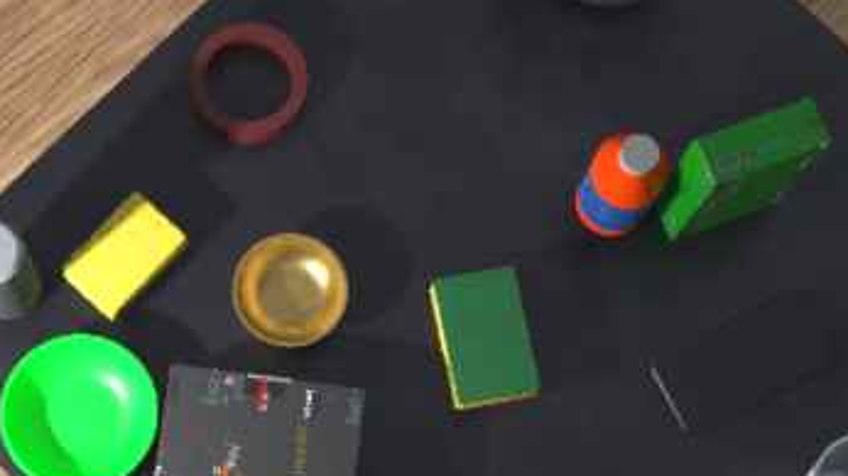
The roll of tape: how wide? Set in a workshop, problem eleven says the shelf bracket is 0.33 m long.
That'd be about 0.1 m.

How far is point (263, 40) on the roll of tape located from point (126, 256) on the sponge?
Approximately 0.22 m.

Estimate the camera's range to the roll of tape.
Maybe 1.75 m.

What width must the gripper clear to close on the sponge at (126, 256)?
Maybe 0.06 m.

